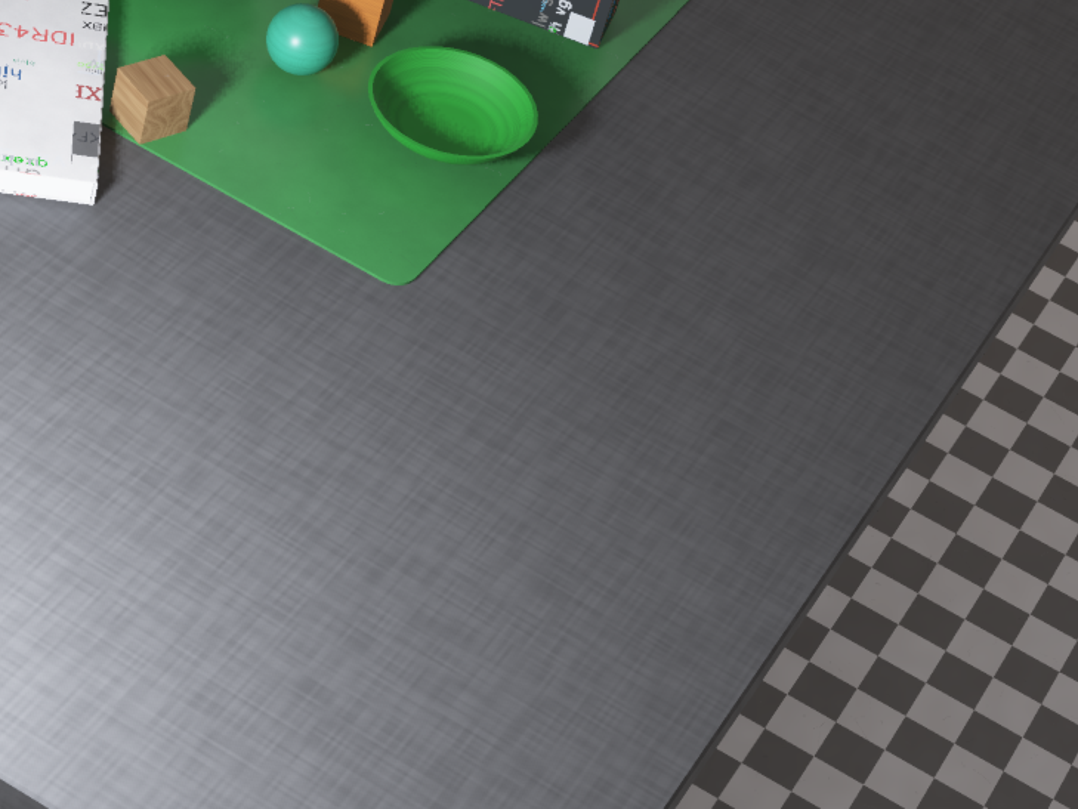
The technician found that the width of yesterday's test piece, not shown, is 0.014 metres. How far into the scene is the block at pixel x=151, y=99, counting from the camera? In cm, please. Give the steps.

Physical size ≈ 5.8 cm
Edge pixels: (110, 111), (192, 87)
Size in pixels = sqrt((192 - 110)^2 + (111 - 87)^2) = 85 px
Focal length ≈ 3200 px
Distance = focal length * physical size / size in pixels = 3200 * 5.8 / 85 = 218.4 cm
